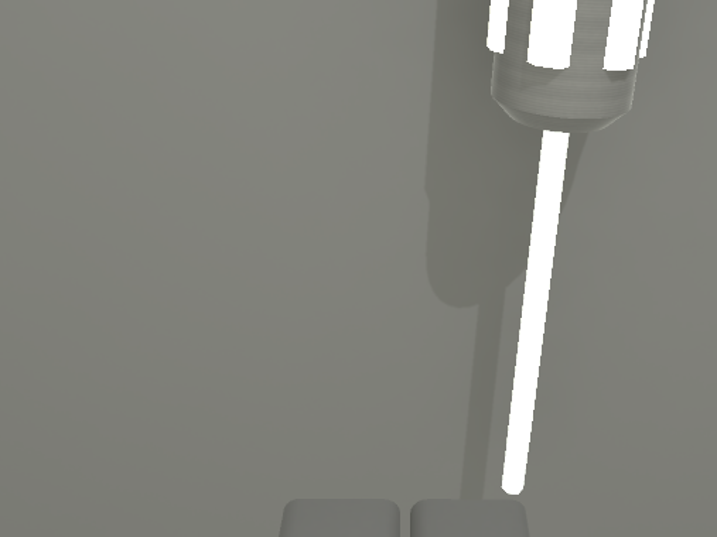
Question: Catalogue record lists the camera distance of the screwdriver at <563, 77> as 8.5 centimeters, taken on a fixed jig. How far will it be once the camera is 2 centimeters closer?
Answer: It works out to 6.5 centimeters.

